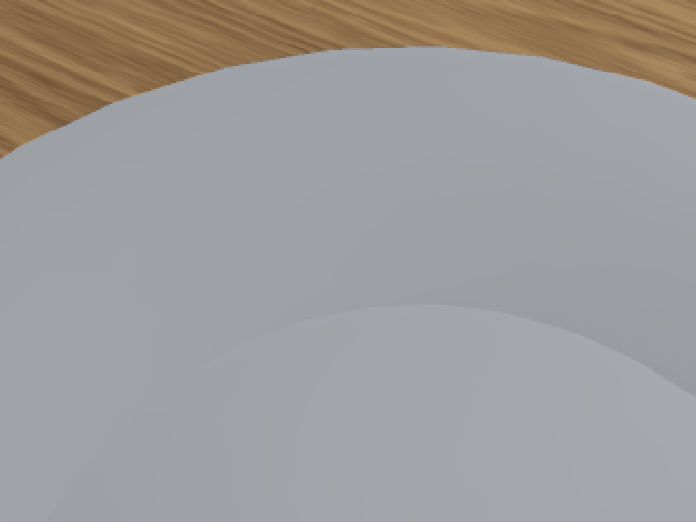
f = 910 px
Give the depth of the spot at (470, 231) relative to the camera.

17.3 cm

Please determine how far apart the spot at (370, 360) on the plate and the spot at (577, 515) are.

4.4 cm

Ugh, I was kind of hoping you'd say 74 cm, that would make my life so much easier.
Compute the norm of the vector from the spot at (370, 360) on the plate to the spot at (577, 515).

4.4 cm

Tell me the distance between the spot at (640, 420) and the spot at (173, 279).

8.7 cm

